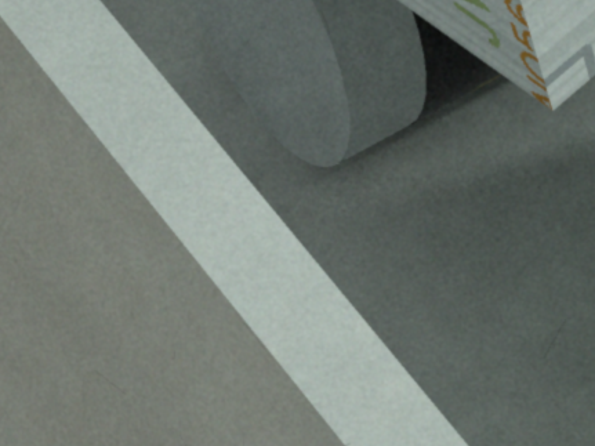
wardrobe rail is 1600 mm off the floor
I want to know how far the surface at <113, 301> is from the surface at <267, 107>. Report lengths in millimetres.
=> 184
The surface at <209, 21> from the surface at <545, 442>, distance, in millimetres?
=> 96
